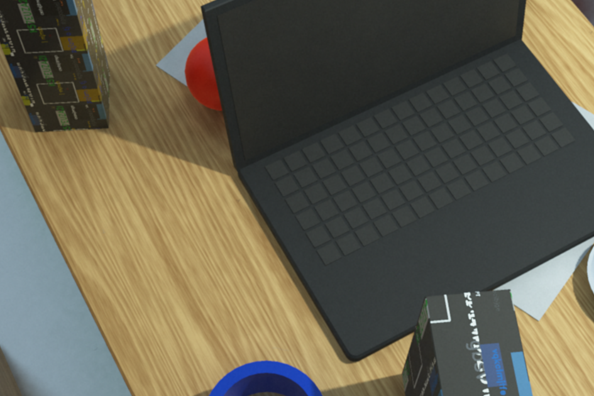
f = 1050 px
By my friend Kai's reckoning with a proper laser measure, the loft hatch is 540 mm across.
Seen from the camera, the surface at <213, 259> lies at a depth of 910 mm.
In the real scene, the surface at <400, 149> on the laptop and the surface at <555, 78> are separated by 178 mm, point to point.
